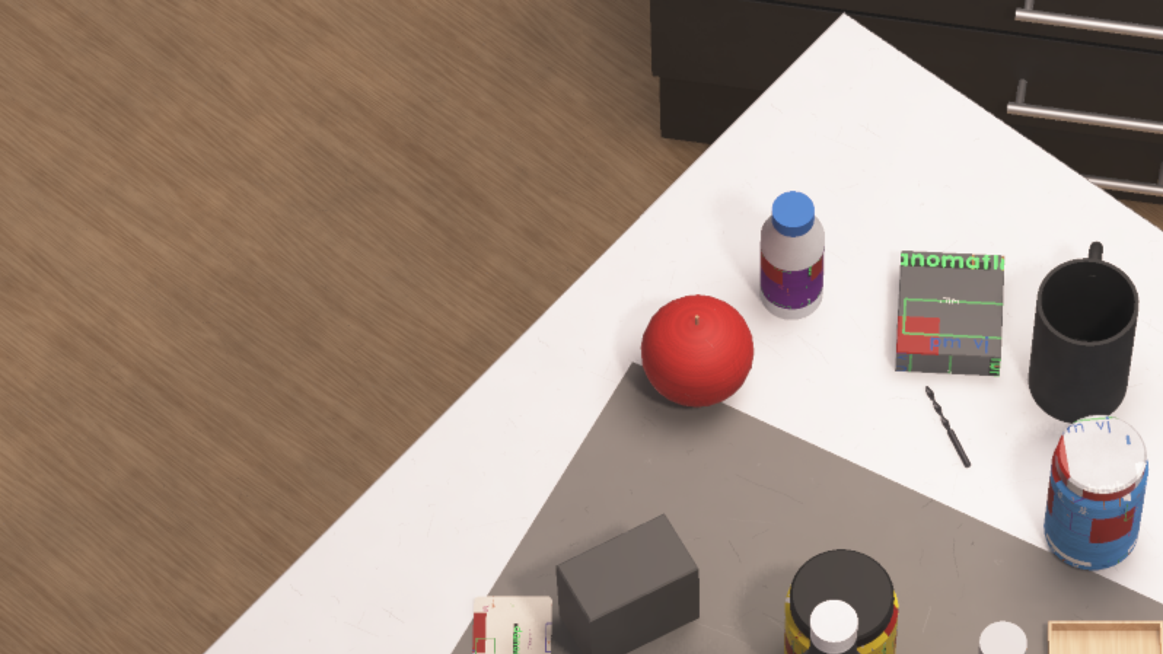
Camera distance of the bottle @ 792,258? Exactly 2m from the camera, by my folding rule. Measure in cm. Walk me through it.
Depth = 200.0 cm, as given
There's nothing to calculate: the depth is 200.0 cm.
